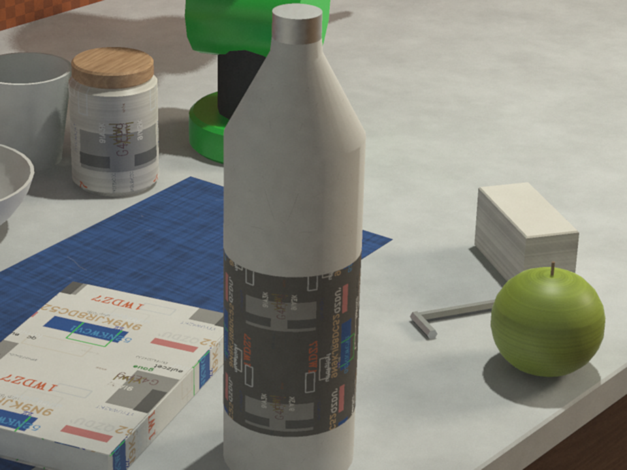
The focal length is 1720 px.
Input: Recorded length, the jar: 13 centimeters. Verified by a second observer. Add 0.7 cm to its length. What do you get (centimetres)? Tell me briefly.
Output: That comes to 13.7 cm.
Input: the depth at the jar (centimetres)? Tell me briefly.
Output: 145.7 cm.
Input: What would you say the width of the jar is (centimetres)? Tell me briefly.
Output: 7.5 cm wide.
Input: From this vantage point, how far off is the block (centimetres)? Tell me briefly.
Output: 132.2 cm.
